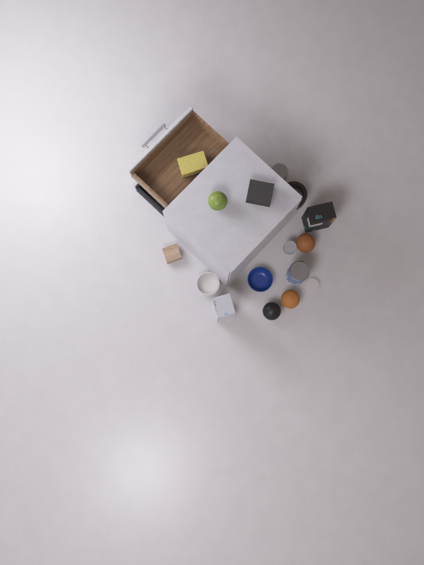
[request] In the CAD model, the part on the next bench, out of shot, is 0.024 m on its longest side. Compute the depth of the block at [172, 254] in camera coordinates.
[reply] The camera is 2.43 m from the block at [172, 254].
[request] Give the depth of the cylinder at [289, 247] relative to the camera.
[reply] 2.42 m or so.
